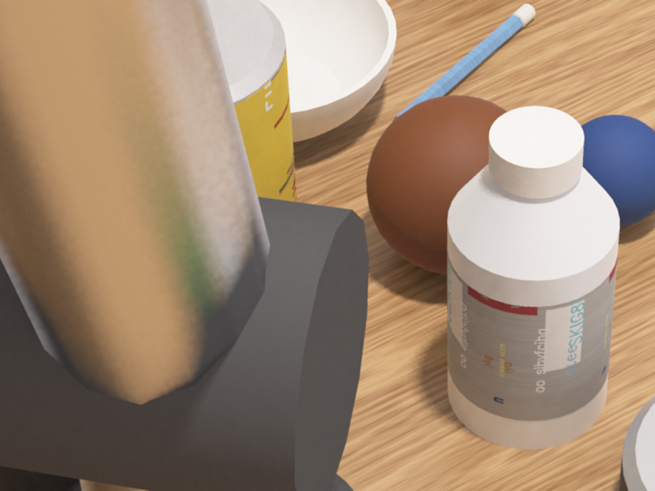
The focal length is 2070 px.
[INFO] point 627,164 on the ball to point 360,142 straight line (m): 0.122
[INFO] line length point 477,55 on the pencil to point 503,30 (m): 0.02
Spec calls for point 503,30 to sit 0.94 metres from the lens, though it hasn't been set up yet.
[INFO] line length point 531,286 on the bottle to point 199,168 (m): 0.221
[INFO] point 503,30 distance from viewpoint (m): 0.881
